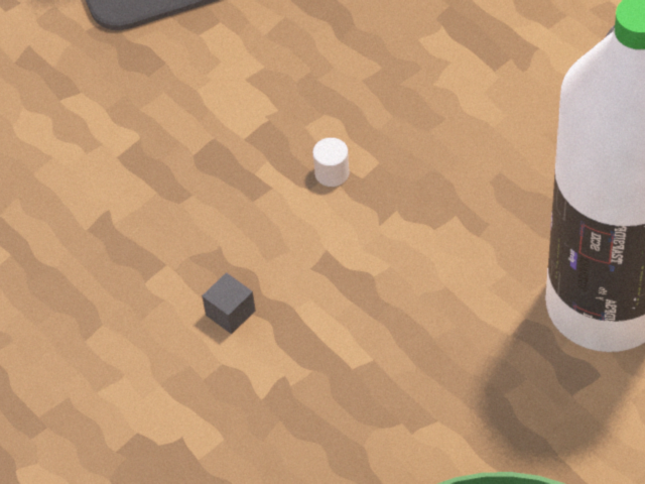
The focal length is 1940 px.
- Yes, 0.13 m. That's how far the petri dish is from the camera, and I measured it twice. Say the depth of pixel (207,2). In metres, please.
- about 1.59 m
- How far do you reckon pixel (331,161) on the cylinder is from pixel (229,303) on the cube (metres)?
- about 0.14 m
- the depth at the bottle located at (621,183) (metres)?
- about 1.22 m
